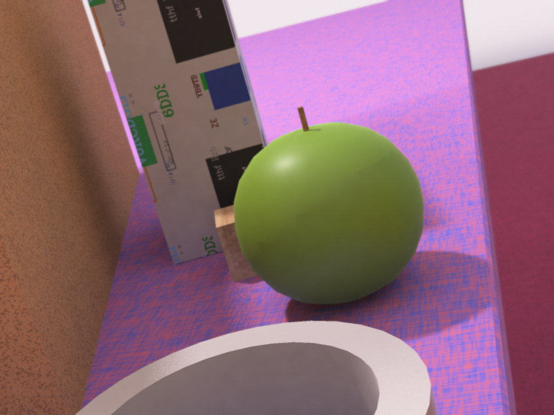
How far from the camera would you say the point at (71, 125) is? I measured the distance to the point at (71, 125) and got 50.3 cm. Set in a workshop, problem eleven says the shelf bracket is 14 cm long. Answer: 50.3 cm
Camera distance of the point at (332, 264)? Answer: ~35.1 cm
